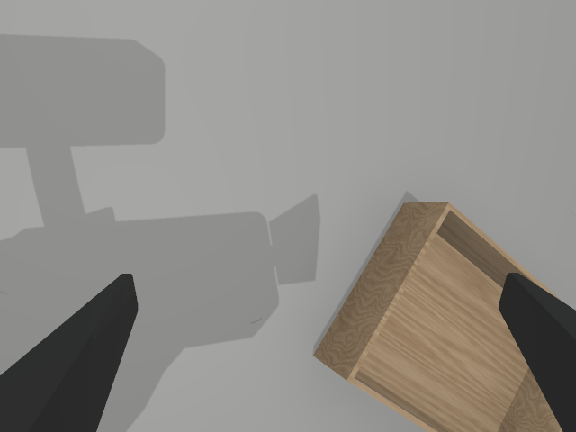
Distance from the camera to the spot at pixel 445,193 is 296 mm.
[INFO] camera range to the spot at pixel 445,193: 296 mm.
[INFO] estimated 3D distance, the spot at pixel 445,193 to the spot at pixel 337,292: 98 mm.
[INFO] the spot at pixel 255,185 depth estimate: 250 mm.
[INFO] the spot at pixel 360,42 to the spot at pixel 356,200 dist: 94 mm.
